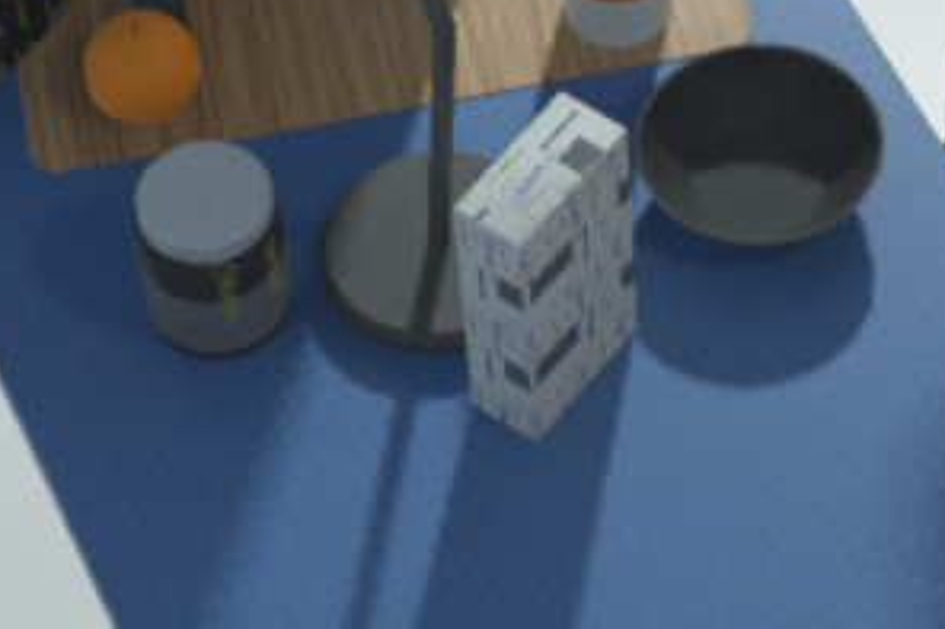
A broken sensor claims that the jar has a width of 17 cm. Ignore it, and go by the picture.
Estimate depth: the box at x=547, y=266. Around 226 cm.
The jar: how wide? Around 7 cm.
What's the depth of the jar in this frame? Around 231 cm.
